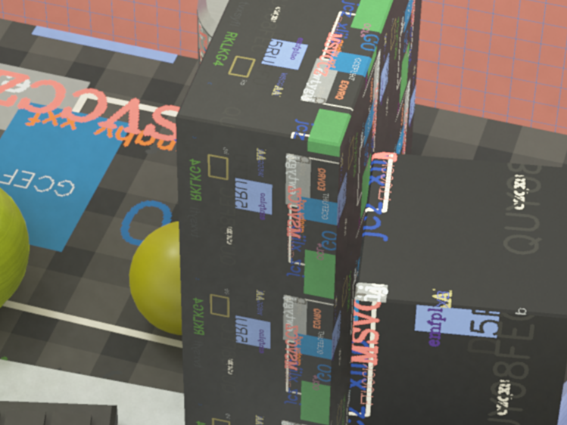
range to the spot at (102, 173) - 102 centimetres
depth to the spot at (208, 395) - 83 centimetres
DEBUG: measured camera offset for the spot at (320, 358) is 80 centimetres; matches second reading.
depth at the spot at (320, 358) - 80 centimetres
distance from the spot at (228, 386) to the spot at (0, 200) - 16 centimetres
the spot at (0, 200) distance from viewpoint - 92 centimetres
